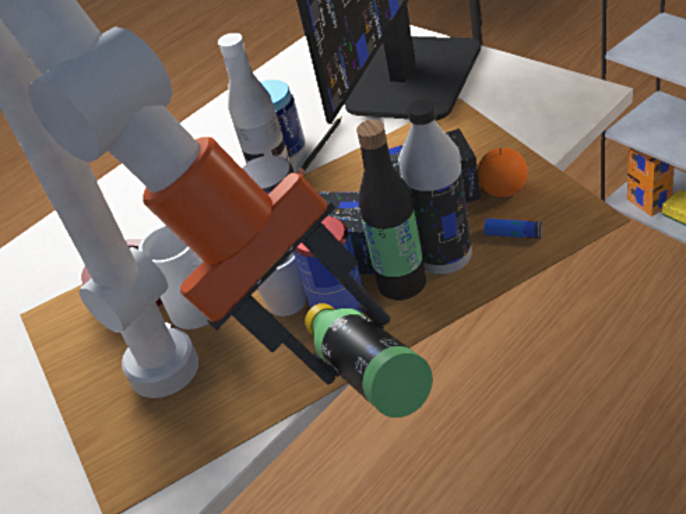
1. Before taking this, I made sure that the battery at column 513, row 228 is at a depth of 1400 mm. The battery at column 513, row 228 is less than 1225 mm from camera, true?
No.
